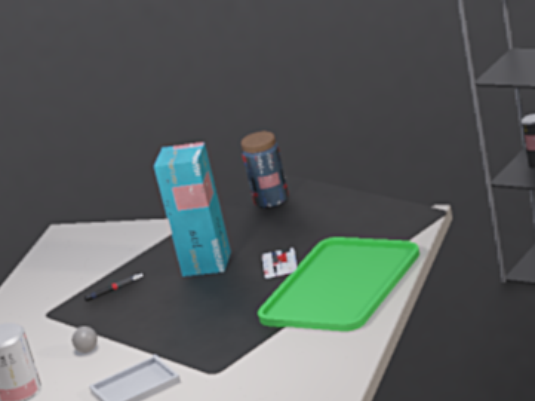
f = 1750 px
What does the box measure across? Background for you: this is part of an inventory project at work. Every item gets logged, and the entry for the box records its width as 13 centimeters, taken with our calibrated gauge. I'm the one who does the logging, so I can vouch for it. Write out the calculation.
Real span ≈ 13.0 cm (your figure)
There's nothing to calculate: the width is 13.0 cm.
